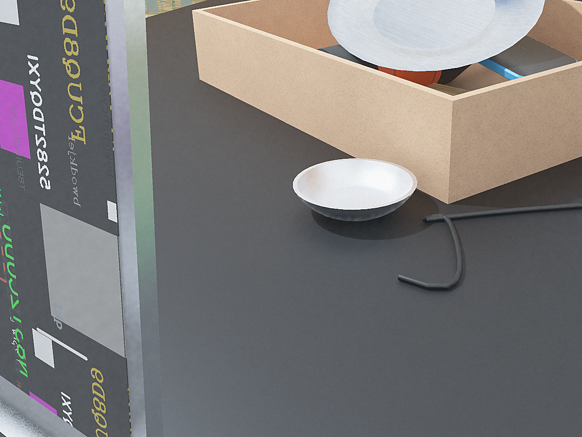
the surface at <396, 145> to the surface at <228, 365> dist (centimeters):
24.7
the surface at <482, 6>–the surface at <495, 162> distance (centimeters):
22.3
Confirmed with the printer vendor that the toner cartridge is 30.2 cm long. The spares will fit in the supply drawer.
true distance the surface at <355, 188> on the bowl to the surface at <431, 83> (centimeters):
22.6
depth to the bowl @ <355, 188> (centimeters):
55.2
